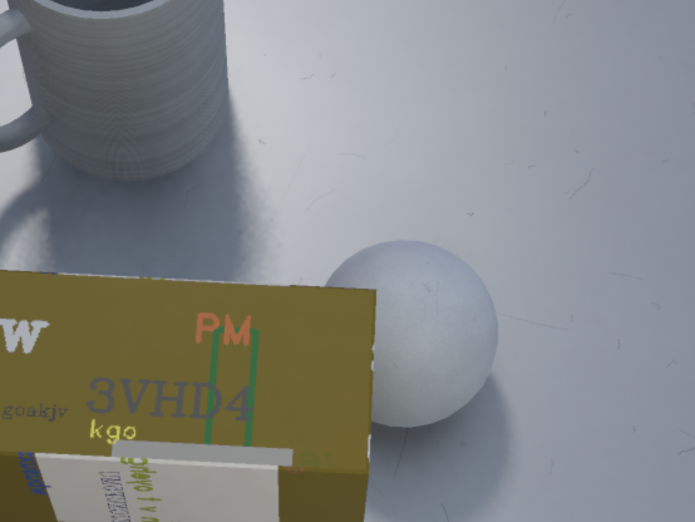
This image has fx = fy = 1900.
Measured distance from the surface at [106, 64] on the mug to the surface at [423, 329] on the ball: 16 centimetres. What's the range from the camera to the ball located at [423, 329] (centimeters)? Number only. 71.2
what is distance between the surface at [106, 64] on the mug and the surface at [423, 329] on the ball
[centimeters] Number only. 16
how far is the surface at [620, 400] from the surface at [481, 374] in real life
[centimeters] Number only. 7.7
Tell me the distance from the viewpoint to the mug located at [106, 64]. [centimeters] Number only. 73.2
